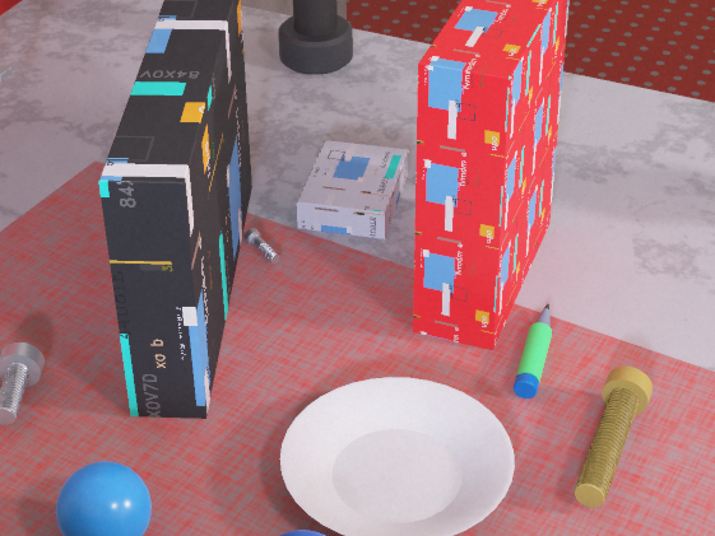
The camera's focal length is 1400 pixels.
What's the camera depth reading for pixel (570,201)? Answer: 115.6 cm
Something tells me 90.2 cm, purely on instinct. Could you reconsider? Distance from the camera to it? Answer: 115.6 cm
